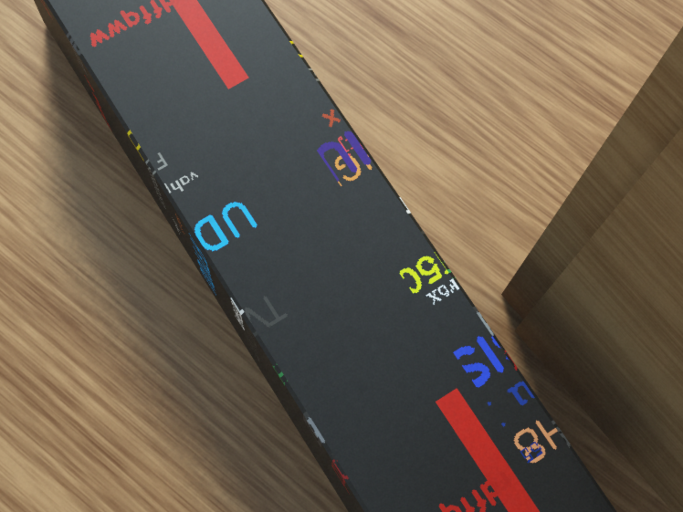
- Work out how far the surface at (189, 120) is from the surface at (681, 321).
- About 11 cm.
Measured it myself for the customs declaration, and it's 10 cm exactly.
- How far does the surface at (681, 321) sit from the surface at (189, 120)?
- It's 10 cm.
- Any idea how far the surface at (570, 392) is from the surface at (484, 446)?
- Straight line: 4.7 cm.
